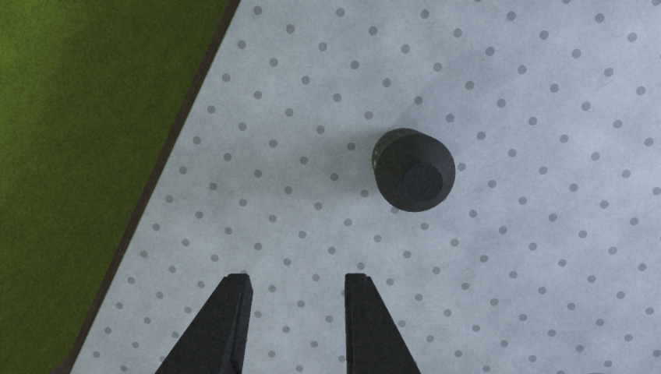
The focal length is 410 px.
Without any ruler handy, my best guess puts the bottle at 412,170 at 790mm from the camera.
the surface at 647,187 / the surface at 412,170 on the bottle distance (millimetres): 308
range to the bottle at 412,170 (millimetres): 316
